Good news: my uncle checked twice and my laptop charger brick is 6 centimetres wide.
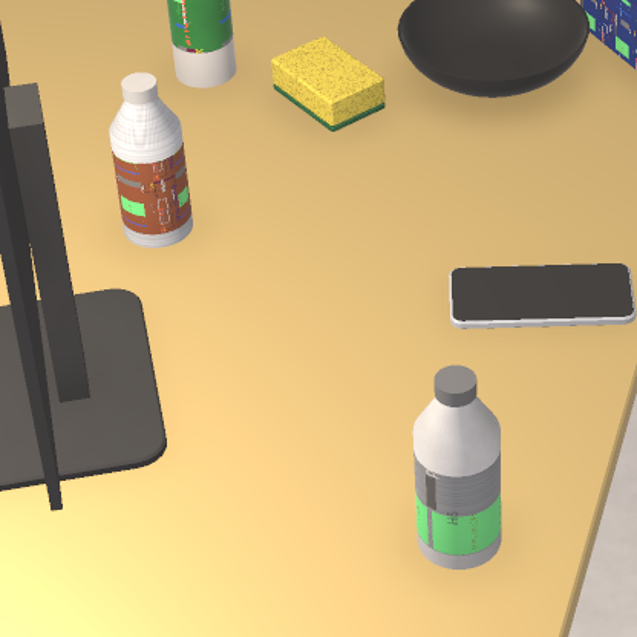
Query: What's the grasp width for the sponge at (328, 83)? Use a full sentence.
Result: Width-wise, the sponge at (328, 83) comes in at 7 centimetres.
